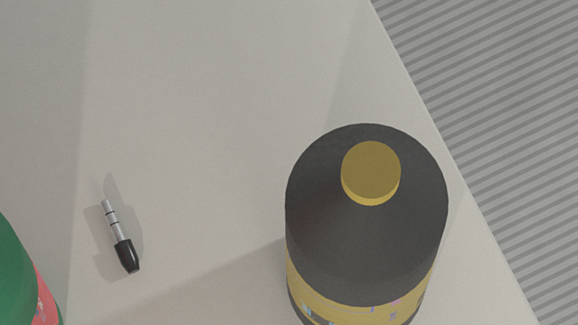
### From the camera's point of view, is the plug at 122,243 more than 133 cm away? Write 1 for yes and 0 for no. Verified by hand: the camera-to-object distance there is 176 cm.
1

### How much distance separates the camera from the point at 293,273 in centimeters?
162 cm

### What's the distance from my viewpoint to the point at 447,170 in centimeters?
179 cm

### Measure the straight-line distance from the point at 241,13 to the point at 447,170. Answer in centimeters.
20 cm

